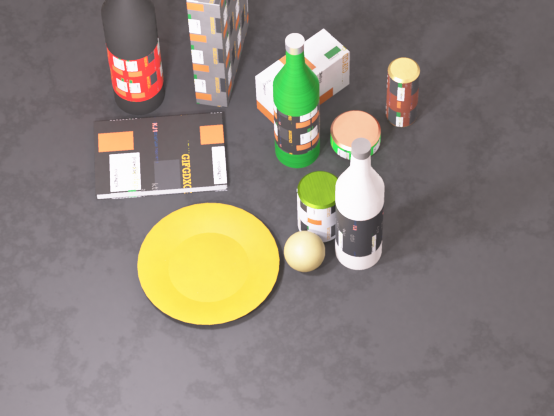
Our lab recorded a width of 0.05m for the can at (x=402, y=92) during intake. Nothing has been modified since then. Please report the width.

0.05m.

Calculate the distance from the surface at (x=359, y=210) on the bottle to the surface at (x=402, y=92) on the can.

Around 0.29m.

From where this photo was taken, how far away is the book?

Around 3.09m.

